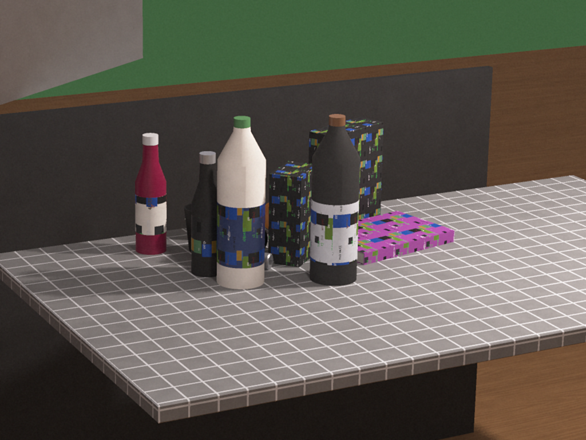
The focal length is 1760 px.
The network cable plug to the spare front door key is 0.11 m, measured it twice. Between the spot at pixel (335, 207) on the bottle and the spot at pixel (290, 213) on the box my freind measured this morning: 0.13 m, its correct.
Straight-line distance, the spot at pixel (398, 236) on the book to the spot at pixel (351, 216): 0.24 m.
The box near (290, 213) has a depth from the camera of 2.98 m.
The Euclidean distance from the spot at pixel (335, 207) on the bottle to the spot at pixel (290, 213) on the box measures 0.13 m.
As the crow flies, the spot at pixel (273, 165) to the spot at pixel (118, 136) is 0.36 m.
